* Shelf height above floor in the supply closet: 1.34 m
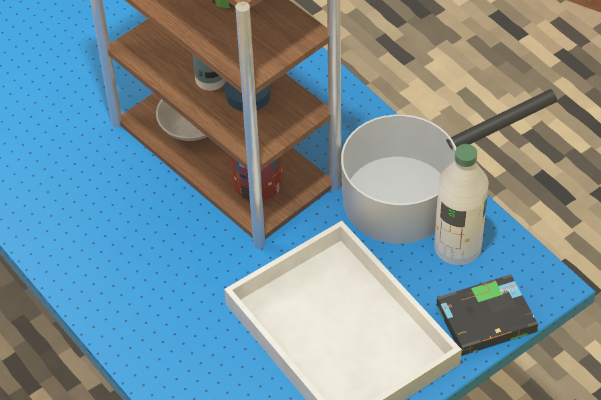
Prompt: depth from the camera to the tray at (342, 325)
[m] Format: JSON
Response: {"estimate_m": 2.3}

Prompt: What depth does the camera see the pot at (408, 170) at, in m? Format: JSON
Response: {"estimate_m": 2.47}

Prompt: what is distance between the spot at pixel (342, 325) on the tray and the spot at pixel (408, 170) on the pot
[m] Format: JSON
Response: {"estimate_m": 0.3}

